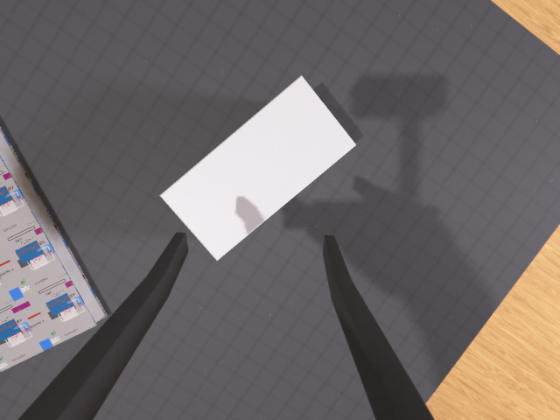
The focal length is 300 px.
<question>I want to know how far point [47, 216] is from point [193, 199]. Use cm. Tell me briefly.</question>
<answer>Just about 16.3 cm.</answer>
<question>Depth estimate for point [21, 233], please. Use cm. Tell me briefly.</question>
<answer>25 cm.</answer>
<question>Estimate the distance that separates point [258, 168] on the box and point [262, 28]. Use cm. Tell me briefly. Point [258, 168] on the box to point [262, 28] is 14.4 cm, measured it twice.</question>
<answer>That's given as 14.4 cm.</answer>
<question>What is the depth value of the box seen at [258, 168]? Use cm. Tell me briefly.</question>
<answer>The camera is 19.7 cm from the box seen at [258, 168].</answer>
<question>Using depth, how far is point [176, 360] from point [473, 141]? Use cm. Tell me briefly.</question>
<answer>34.1 cm</answer>
